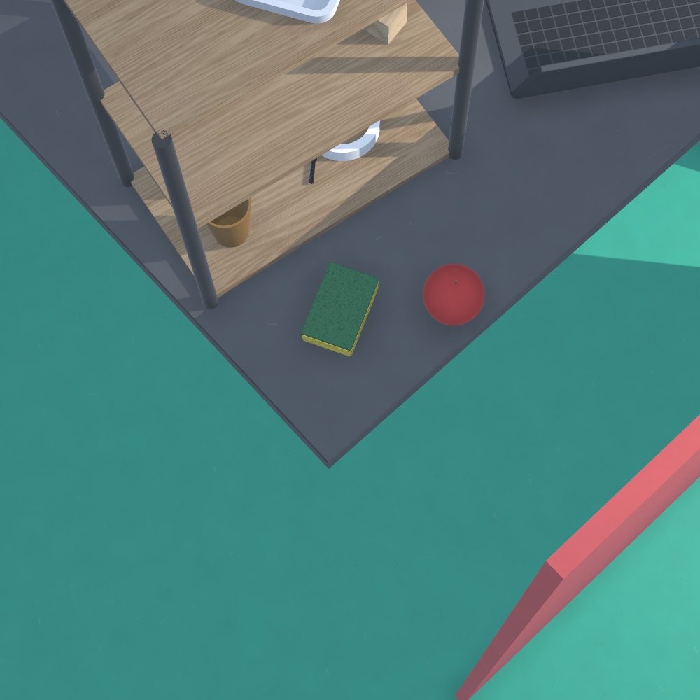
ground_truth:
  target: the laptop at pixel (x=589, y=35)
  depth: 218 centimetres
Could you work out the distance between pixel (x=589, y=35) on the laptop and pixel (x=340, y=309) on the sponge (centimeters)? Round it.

63 centimetres

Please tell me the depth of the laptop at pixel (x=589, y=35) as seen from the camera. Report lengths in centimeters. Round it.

218 centimetres

